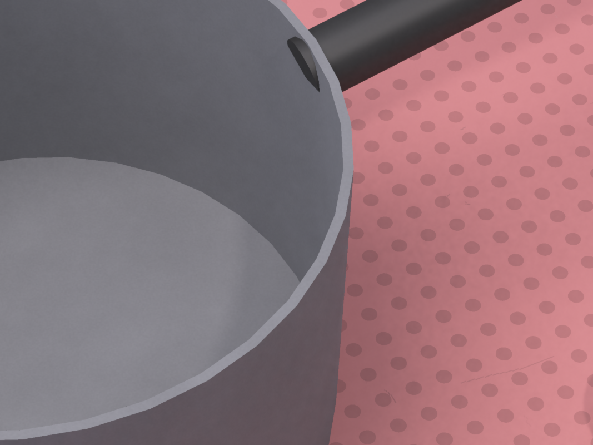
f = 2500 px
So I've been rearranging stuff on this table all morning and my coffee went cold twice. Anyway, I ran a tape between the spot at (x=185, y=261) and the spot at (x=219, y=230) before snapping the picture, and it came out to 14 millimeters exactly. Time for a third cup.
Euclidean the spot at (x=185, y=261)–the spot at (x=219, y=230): 14 millimeters
